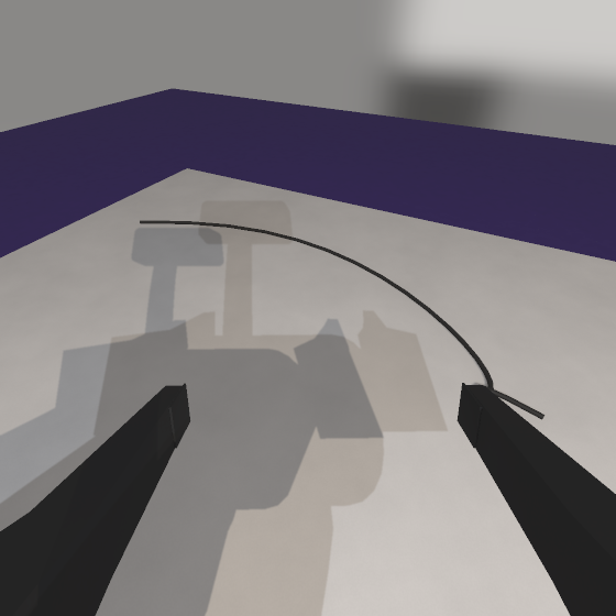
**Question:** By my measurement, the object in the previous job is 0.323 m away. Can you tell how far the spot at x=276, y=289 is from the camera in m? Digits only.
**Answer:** 0.338

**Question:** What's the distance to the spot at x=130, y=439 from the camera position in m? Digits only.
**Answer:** 0.106

